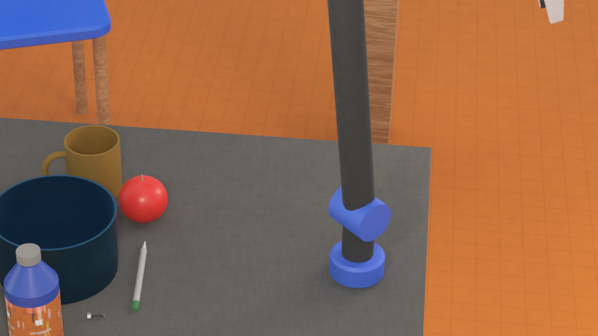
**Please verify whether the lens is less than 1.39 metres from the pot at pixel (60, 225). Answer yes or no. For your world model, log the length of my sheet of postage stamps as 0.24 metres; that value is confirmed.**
no

